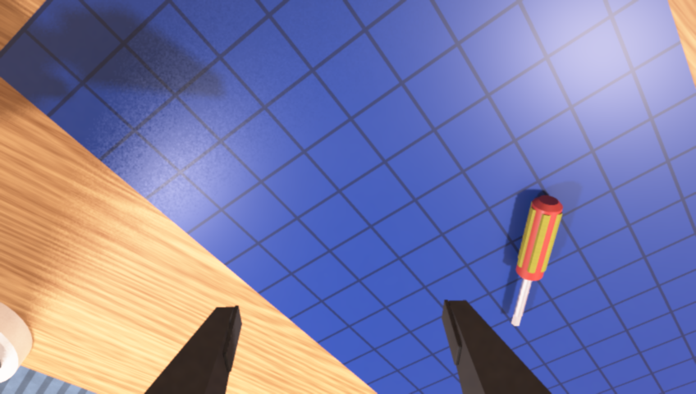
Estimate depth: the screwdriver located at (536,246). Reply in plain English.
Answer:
Relative to the camera, the screwdriver located at (536,246) sits at a depth of 27 cm.
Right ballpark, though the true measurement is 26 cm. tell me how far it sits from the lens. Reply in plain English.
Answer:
Relative to the camera, the screwdriver located at (536,246) sits at a depth of 26 cm.
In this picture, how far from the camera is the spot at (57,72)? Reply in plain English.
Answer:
In camera coordinates, the spot at (57,72) has a depth of 21.8 cm.
